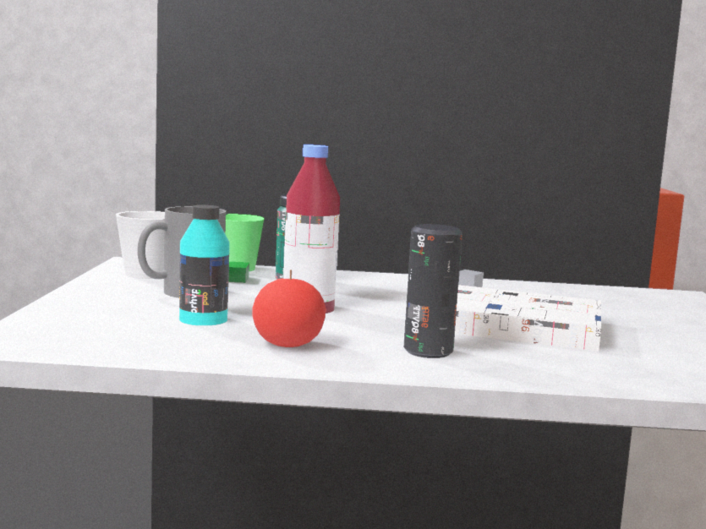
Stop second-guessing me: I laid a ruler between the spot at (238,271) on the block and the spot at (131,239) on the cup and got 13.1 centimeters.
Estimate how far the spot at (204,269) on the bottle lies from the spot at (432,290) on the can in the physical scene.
22.4 centimeters.
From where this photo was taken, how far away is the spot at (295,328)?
74.5 centimeters.
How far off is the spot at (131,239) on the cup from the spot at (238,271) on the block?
13.1 centimeters.
